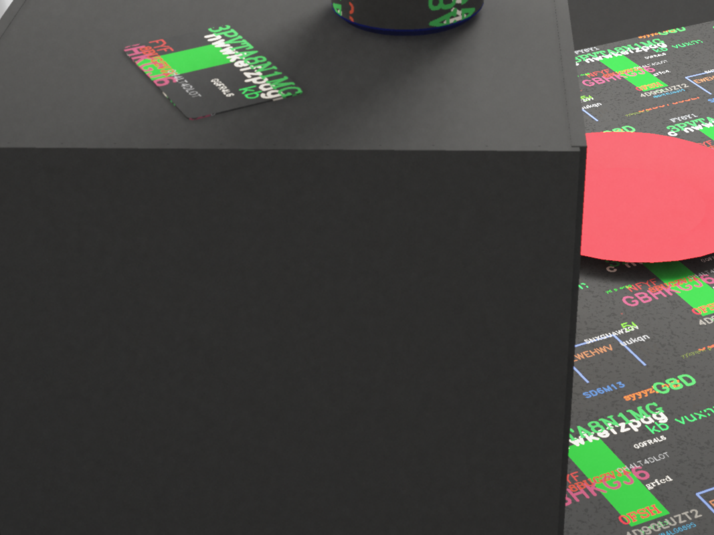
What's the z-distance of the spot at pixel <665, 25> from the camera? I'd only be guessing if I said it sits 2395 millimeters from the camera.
~3087 millimeters
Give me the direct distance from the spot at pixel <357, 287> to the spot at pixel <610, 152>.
~669 millimeters
